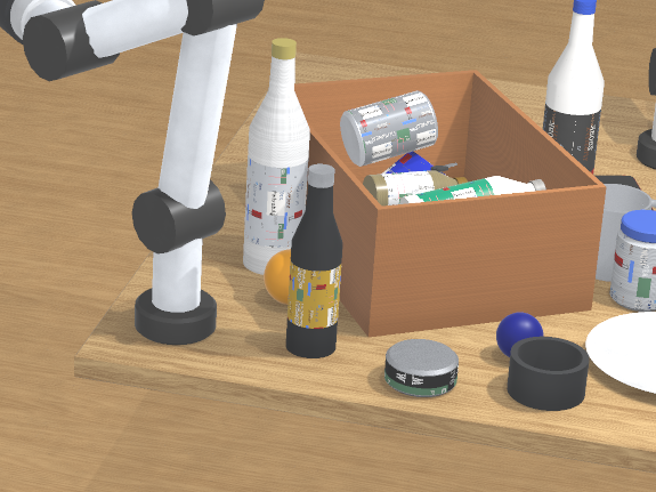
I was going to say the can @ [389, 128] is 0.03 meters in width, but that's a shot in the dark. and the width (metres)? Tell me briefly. Something like 0.07 meters.
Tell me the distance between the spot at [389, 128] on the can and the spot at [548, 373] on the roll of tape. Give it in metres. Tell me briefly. ~0.47 meters
